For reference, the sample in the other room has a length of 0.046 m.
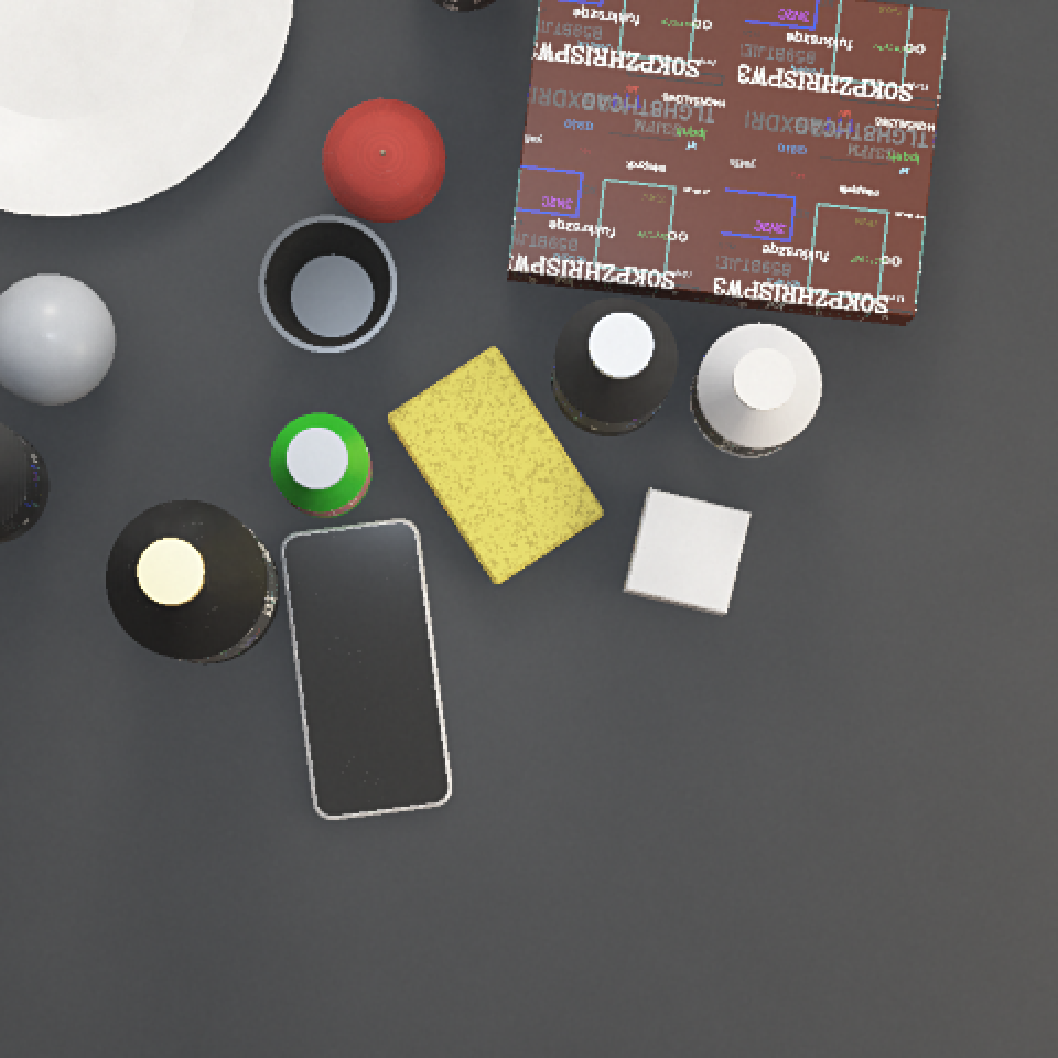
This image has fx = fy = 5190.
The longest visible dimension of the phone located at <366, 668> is 0.15 m.
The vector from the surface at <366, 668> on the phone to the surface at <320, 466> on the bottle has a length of 0.15 m.
